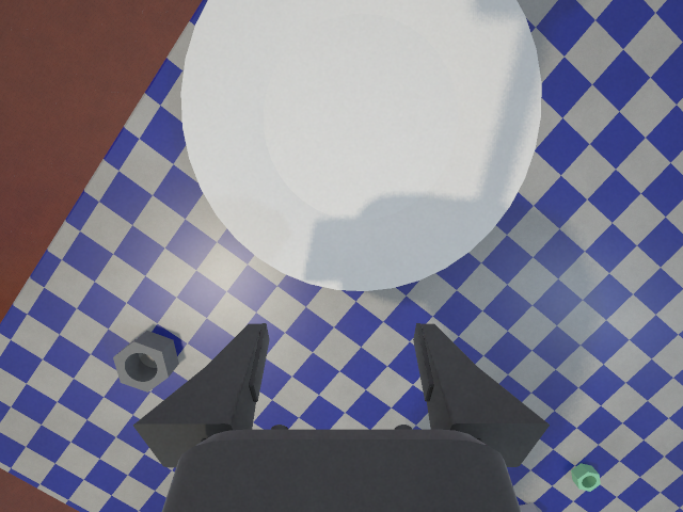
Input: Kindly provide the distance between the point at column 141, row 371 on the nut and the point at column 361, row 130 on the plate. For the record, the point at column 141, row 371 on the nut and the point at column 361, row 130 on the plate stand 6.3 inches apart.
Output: 6.3 inches.
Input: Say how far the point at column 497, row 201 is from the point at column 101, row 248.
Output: 7.3 inches.
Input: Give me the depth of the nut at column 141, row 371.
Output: 7.3 inches.
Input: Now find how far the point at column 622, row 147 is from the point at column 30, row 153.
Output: 41.9 inches.
